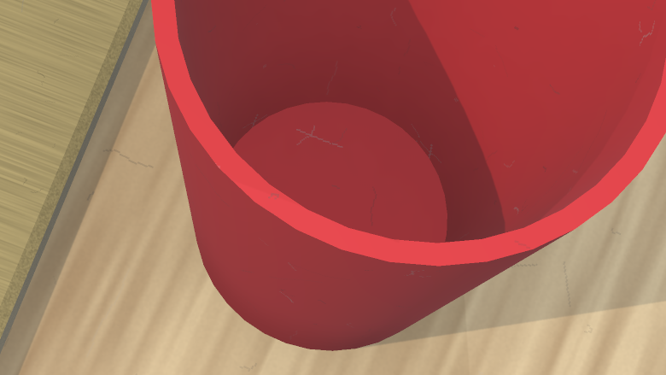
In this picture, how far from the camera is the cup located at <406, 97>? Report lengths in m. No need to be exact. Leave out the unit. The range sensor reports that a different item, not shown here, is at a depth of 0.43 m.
0.33
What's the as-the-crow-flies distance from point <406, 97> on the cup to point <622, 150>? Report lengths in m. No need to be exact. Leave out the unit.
0.1
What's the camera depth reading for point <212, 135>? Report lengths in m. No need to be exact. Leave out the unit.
0.23
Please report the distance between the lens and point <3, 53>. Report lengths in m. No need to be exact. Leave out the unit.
0.33
